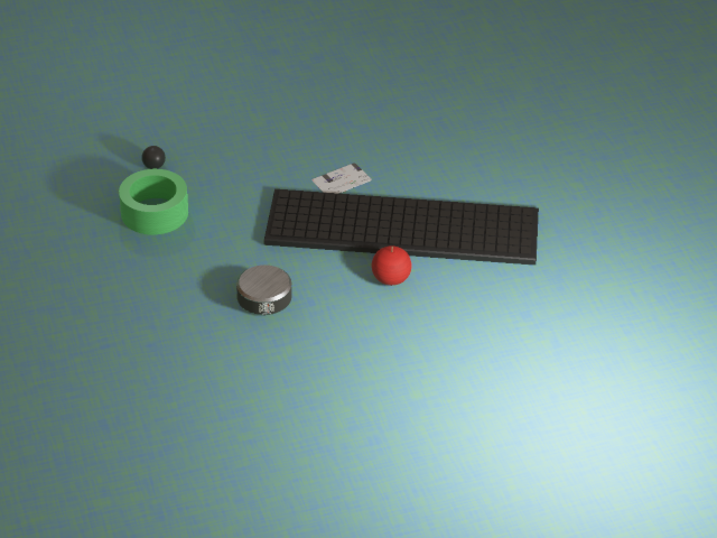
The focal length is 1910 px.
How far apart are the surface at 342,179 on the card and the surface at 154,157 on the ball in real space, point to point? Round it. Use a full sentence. The straight-line distance between the surface at 342,179 on the card and the surface at 154,157 on the ball is 0.3 metres.
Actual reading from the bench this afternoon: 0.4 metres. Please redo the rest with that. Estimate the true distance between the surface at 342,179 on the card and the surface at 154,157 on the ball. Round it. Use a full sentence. The Euclidean distance from the surface at 342,179 on the card to the surface at 154,157 on the ball measures 0.4 metres.
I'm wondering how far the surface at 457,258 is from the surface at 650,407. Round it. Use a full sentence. Going straight from the surface at 650,407 to the surface at 457,258 covers 0.5 metres.
